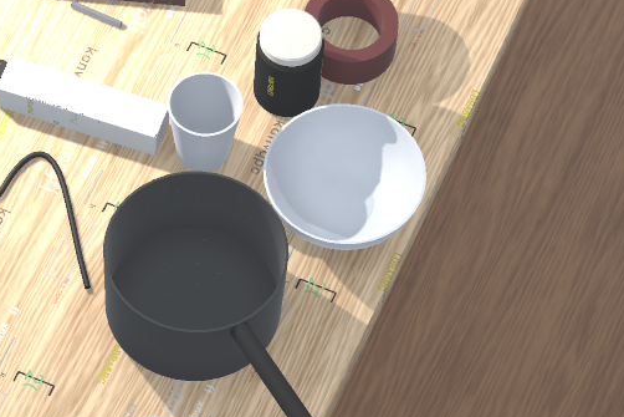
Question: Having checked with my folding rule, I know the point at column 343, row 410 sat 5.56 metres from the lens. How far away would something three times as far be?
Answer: 16.68 metres

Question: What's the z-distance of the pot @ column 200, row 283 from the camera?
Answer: approximately 4.64 metres

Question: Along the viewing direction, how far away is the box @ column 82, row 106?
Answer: approximately 4.7 metres

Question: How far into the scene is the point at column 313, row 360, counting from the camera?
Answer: approximately 4.6 metres

